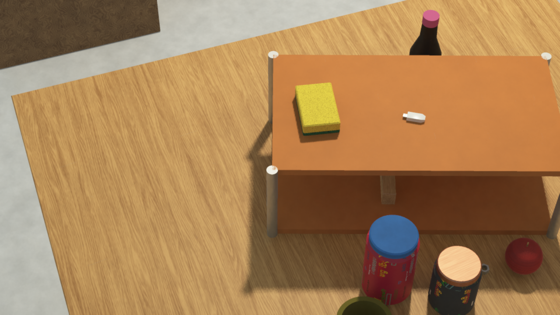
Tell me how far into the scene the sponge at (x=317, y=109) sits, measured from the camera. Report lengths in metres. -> 1.78m
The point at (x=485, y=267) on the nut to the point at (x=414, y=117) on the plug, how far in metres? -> 0.29m
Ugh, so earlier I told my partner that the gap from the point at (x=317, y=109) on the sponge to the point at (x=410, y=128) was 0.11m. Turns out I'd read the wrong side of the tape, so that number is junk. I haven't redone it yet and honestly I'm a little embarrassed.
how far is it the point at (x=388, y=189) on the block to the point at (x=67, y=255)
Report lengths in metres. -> 0.58m
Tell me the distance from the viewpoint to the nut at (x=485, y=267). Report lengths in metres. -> 1.81m
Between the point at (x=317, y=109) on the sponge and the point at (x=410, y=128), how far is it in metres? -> 0.16m
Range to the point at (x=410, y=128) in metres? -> 1.79m
